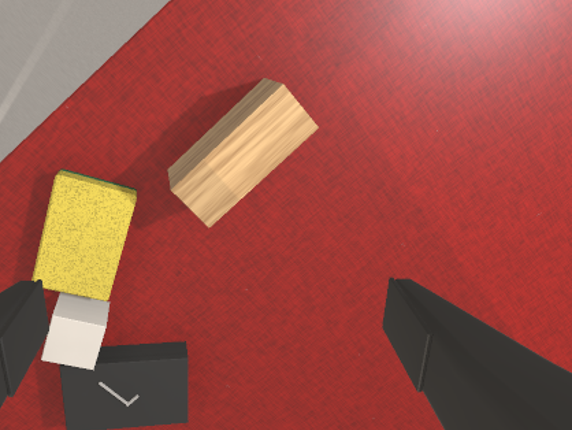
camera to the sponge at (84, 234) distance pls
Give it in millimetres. 448
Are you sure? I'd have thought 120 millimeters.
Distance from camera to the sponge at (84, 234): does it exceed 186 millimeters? Yes
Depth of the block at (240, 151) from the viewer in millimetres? 415
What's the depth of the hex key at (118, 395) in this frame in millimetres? 500
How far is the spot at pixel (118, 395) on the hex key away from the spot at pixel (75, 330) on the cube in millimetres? 96
